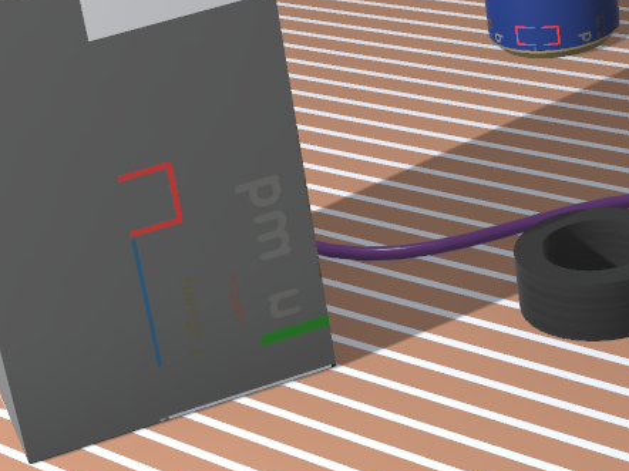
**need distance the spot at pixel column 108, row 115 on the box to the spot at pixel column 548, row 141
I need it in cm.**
22.5 cm.

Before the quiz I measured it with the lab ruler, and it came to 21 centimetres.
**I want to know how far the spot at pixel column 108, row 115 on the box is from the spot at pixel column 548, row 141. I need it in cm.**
21 cm.

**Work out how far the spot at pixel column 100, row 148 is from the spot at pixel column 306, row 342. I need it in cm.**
8.5 cm.

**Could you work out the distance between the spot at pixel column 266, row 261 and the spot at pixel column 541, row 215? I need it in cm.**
11.2 cm.

